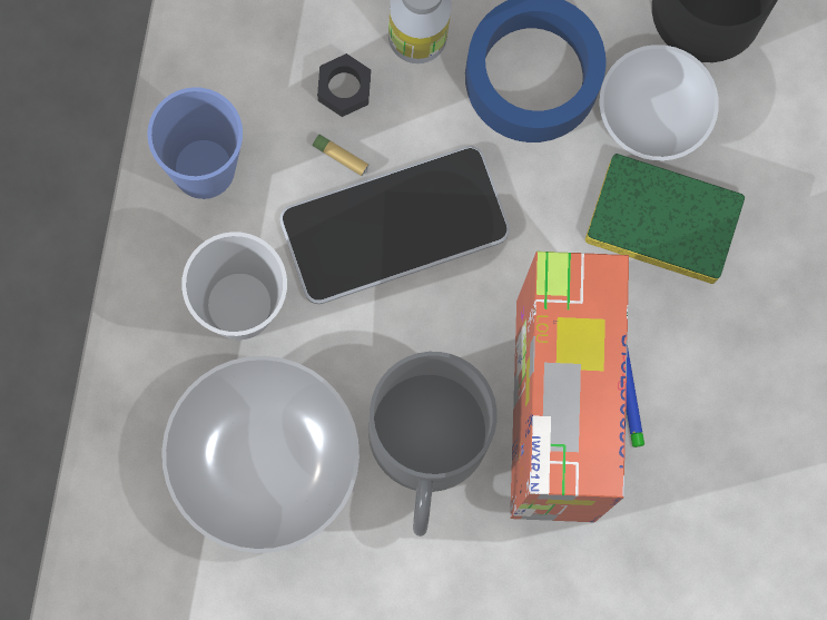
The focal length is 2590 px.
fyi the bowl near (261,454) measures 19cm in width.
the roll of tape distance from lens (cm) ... 260
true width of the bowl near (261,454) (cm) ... 19
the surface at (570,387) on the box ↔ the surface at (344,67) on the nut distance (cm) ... 48
